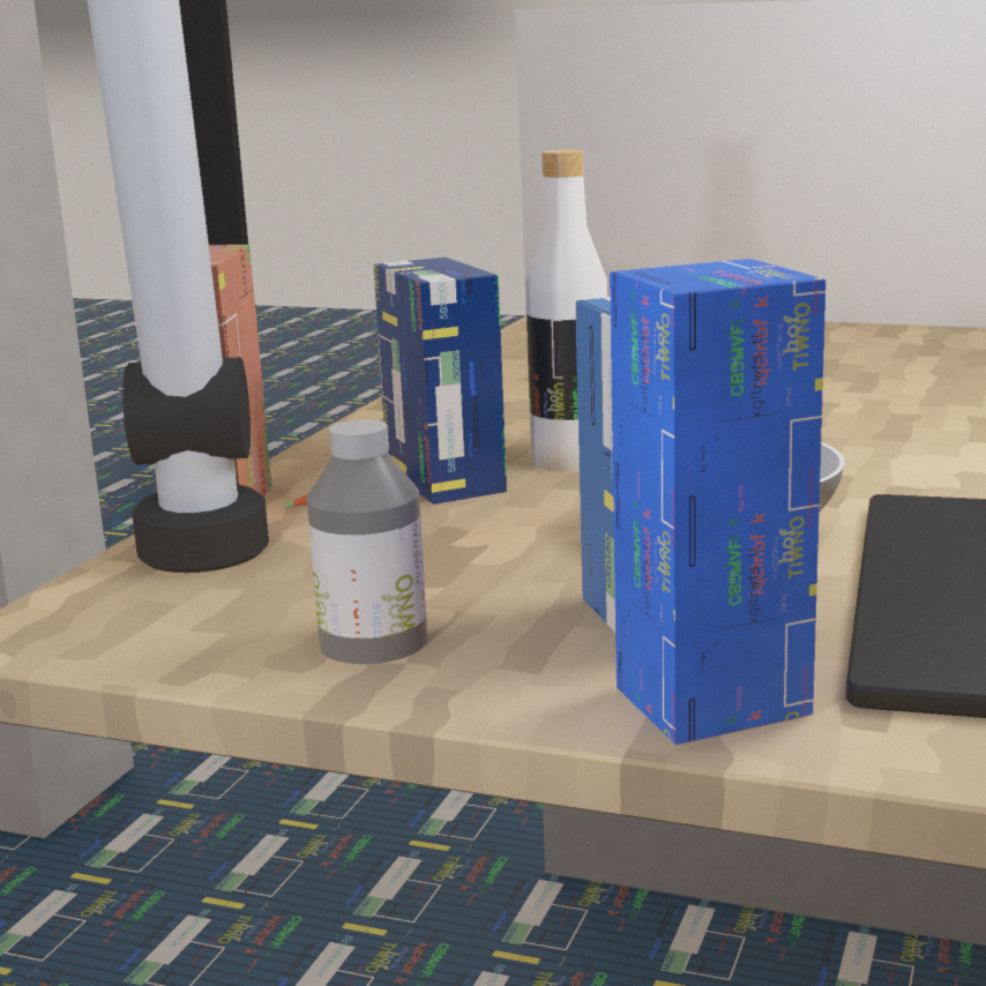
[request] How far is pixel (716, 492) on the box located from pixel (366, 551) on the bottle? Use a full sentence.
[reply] In the real scene, pixel (716, 492) on the box and pixel (366, 551) on the bottle are separated by 20.1 centimetres, point to point.
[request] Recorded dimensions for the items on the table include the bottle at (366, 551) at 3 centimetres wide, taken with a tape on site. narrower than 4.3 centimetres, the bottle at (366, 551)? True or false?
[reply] True
